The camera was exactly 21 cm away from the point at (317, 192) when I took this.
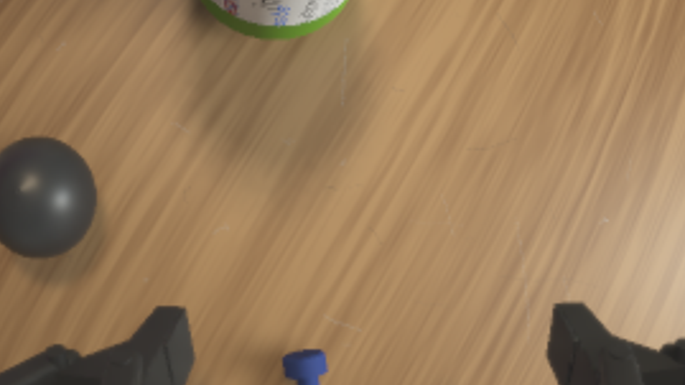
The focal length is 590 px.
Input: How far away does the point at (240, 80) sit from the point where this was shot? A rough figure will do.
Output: Approx. 21 cm.
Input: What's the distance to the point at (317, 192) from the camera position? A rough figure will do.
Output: 21 cm.
